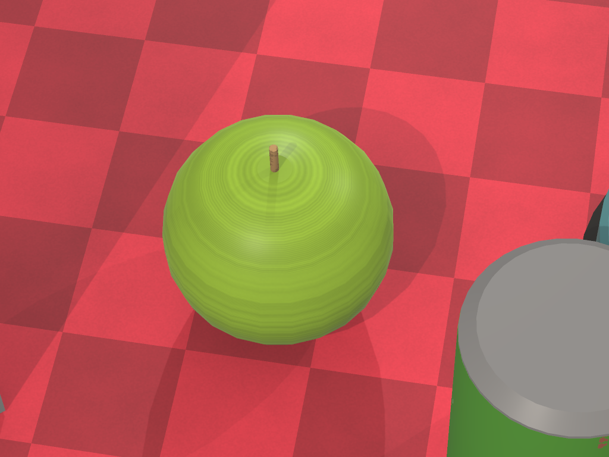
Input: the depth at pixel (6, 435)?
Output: ~0.588 m.
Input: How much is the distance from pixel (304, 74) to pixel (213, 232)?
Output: ~0.117 m.
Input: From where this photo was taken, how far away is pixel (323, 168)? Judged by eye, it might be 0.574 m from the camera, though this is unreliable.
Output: ~0.563 m.
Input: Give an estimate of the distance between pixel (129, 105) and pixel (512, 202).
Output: ~0.132 m.
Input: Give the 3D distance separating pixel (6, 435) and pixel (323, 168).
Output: ~0.126 m.
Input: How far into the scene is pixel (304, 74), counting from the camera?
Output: ~0.66 m.
